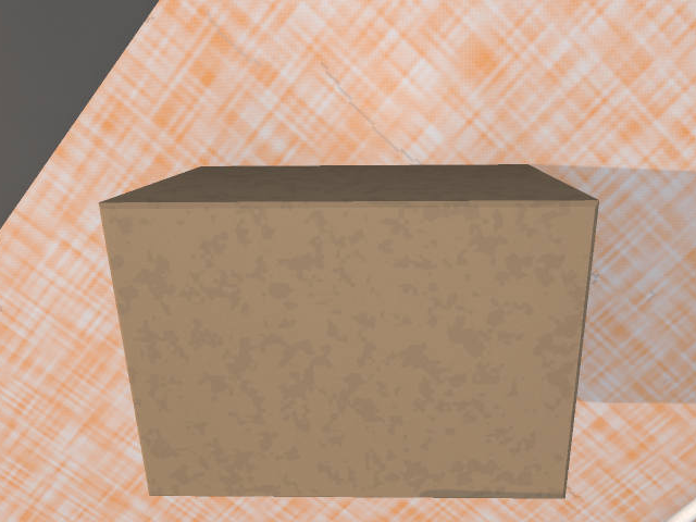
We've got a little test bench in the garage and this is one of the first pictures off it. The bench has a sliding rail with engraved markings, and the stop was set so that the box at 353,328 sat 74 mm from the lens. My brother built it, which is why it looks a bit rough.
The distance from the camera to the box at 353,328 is 74 mm.
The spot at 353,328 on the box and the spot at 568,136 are 62 mm apart.
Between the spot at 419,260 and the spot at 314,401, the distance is 27 mm.
